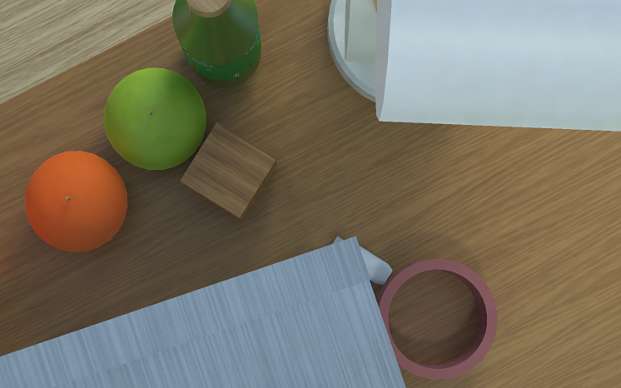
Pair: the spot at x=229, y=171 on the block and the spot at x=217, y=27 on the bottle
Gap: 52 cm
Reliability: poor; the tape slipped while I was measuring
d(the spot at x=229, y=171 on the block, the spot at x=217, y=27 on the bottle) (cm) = 15.3
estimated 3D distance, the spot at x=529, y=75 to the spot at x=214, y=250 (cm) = 60.1
